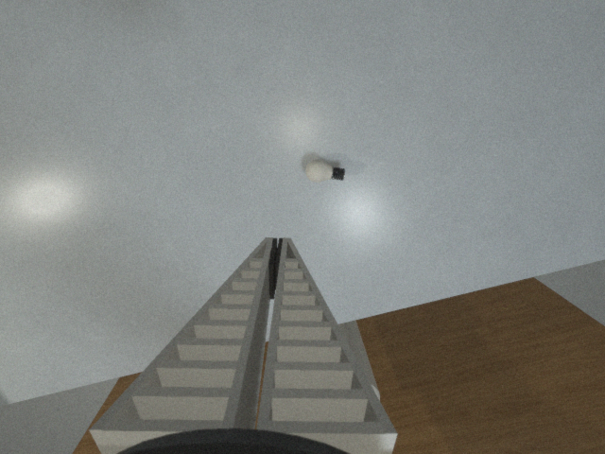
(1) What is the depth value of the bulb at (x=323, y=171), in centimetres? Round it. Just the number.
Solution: 39
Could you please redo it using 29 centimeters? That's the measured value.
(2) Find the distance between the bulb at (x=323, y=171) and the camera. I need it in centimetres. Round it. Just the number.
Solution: 29
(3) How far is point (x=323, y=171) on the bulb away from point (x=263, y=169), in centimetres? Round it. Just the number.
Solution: 6
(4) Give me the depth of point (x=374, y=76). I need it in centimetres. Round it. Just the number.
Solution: 28
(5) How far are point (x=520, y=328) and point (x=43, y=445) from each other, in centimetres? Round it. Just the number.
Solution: 150
